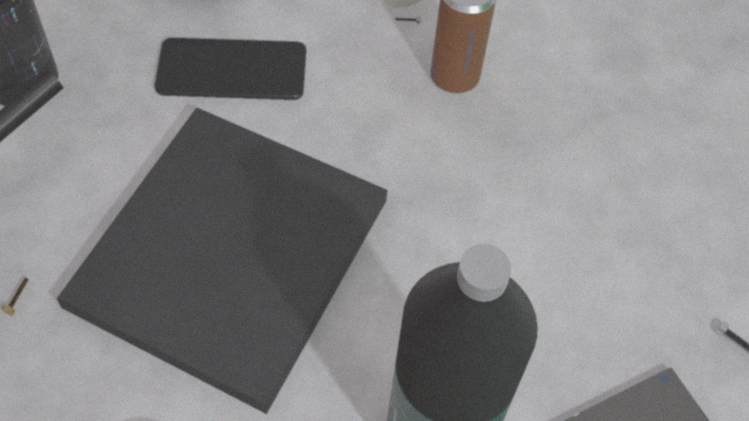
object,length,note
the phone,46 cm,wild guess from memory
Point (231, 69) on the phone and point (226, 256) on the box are 23 cm apart.
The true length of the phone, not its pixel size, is 15.6 cm.
